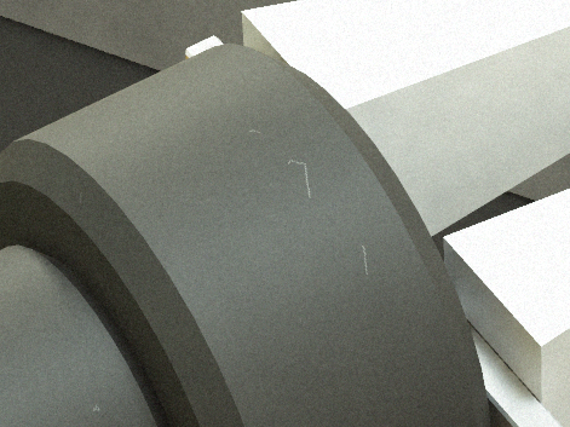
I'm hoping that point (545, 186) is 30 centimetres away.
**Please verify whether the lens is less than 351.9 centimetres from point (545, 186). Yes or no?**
yes

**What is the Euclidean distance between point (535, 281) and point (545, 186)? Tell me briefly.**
That's roughly 140 centimetres.

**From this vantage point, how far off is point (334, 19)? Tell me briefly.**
Maybe 100.3 centimetres.

